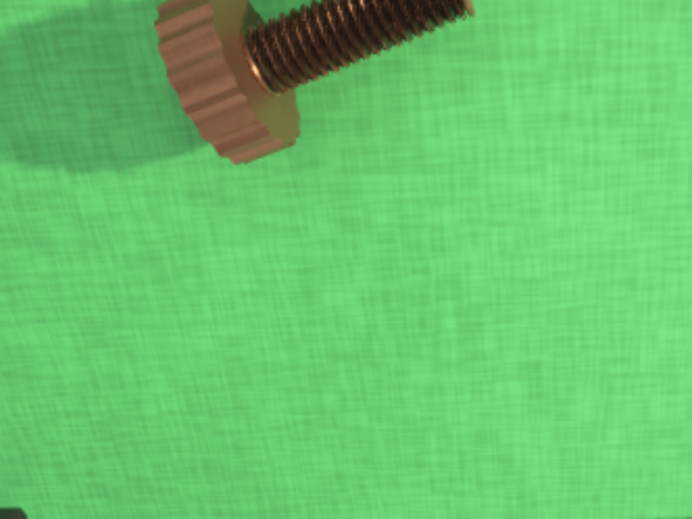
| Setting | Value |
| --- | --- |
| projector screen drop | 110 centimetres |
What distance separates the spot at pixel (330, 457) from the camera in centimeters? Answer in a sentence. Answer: The camera is 25.3 centimetres from the spot at pixel (330, 457).
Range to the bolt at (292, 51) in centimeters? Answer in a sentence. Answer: The camera is 18.3 centimetres from the bolt at (292, 51).
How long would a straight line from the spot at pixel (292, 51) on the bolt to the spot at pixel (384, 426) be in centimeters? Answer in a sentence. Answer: That's roughly 11.6 centimetres.
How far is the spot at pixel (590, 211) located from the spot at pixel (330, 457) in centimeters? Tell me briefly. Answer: Straight line: 11 centimetres.
